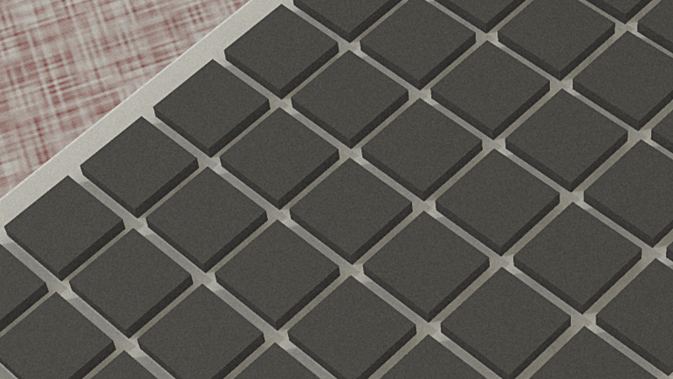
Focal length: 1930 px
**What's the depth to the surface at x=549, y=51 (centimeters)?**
The surface at x=549, y=51 sits about 37.2 cm away.

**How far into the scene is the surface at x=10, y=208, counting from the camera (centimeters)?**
The camera is 36.5 cm from the surface at x=10, y=208.

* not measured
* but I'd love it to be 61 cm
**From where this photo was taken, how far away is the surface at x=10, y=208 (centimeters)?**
That's 36.5 cm.

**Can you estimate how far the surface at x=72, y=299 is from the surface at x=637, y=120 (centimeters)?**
Around 11 cm, point to point.

